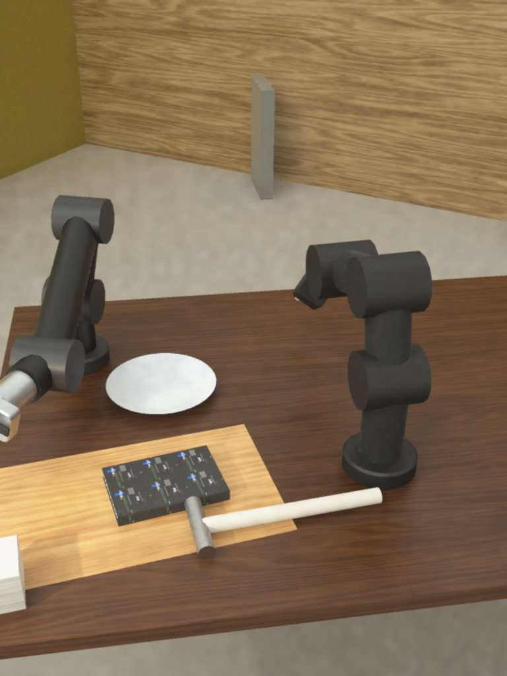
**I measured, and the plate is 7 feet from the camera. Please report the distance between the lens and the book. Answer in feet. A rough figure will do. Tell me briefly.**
The book has a depth from the camera of 6 feet.

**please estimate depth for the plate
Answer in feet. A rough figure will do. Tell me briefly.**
The range from the camera to the plate is 7 feet.

